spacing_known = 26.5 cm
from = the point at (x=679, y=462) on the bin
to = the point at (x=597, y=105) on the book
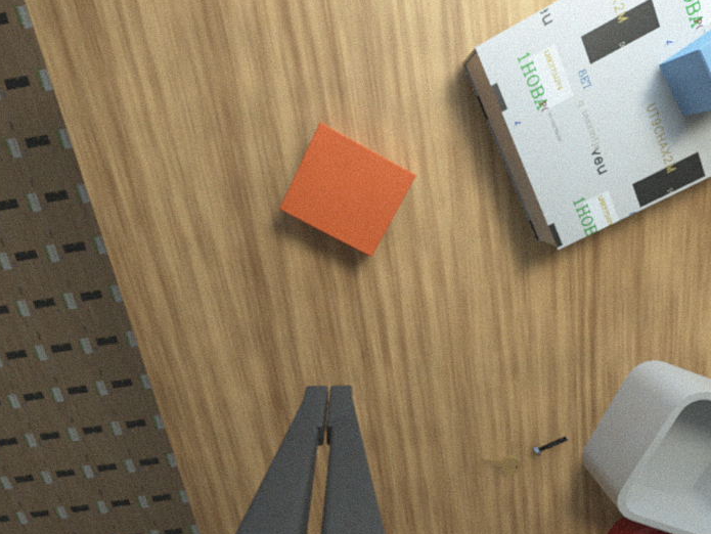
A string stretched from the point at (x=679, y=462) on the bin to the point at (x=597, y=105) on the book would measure 26.5 cm.
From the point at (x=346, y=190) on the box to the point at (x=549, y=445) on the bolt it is 23.2 cm.
